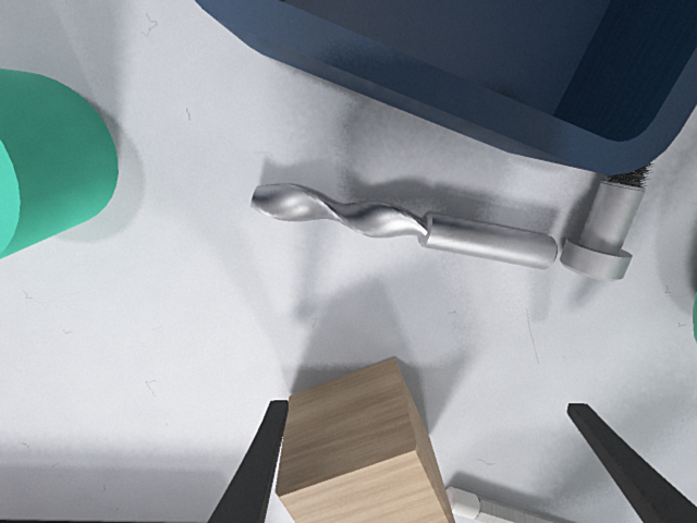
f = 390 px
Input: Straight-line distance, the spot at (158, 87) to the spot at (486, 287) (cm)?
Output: Looks like 12.1 cm.
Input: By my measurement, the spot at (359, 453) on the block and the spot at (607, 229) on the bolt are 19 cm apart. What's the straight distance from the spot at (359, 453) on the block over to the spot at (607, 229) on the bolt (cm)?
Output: The stated value is 19 cm.
